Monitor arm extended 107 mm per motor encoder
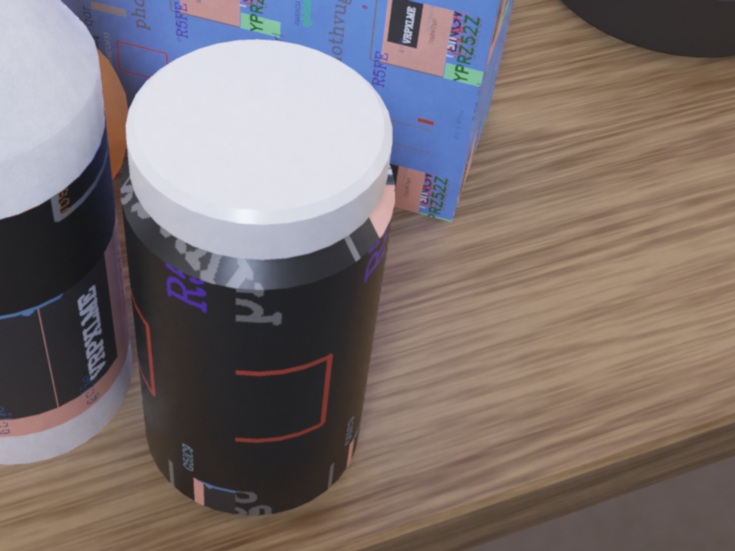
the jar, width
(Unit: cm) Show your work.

Distance ≈ 27.9 cm
Opposite edges: (130, 283), (383, 271)
Apparent size = √((383 - 130)² + (283 - 271)²) = 253 px
Focal length ≈ 1180 px
True size = distance × apparent size / focal length = 27.9 × 253 / 1180 = 6.0 cm
